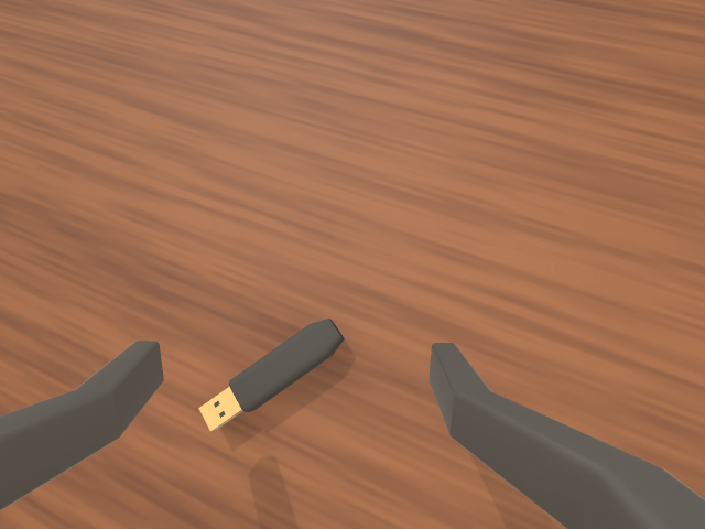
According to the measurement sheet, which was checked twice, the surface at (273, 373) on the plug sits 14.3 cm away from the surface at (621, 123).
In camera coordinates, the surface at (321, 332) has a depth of 12.1 cm.
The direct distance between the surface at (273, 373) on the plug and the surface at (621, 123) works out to 14.3 cm.
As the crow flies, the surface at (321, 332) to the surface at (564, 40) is 13.9 cm.
